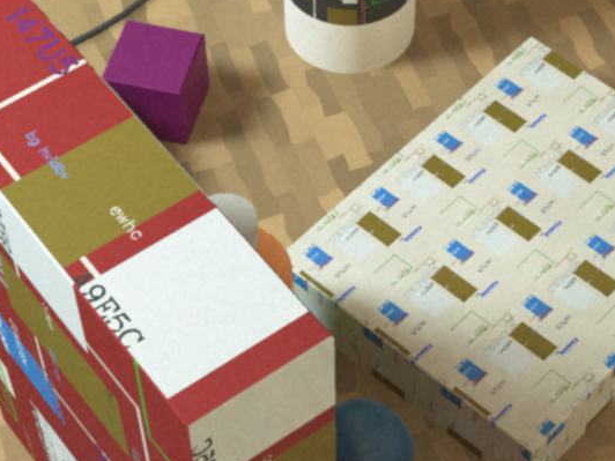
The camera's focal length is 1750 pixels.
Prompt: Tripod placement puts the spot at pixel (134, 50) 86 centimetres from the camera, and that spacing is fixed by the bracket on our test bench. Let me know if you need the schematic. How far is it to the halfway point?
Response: It works out to 43 centimetres.

